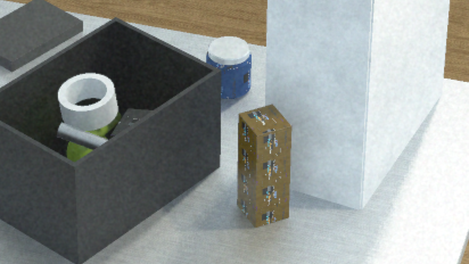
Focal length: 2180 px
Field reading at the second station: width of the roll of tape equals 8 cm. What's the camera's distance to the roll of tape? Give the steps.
Physical size = 8.0 cm (from the question)
Opposite edges: (61, 107), (116, 97)
Size in the image = sqrt((116 - 61)^2 + (107 - 97)^2) = 56 px
Depth = focal length * physical size / size in the image = 2180 * 8.0 / 56 = 311.4 cm
